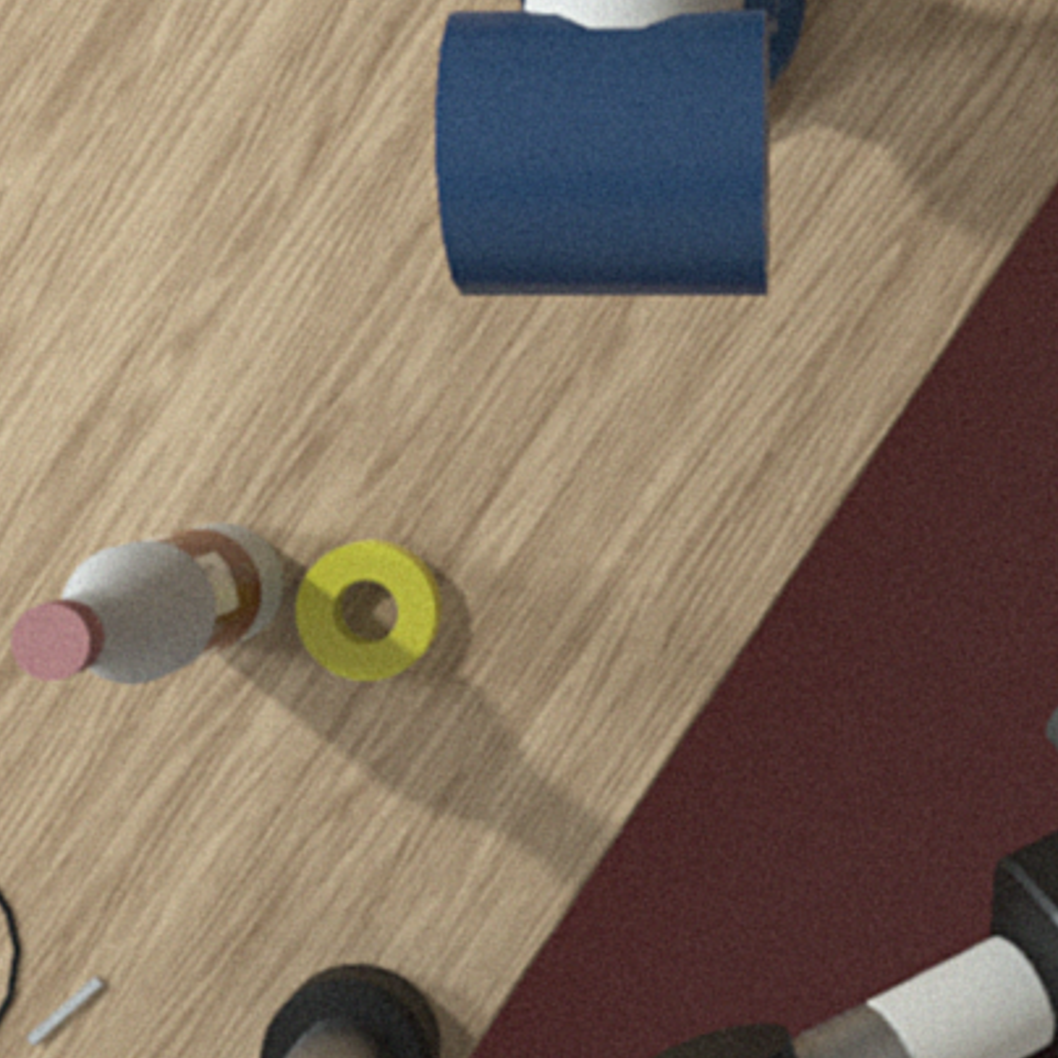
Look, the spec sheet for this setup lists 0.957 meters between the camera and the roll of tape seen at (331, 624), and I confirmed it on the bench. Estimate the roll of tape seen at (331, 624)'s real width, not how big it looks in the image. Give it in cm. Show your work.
Depth ≈ 95.7 cm (given)
Endpoints: (303, 642), (432, 578)
Size in the image = √((432 - 303)² + (642 - 578)²) = 144 px
Focal length ≈ 2080 px
True size = depth · size in the image / focal length = 95.7 · 144 / 2080 = 6.6 cm
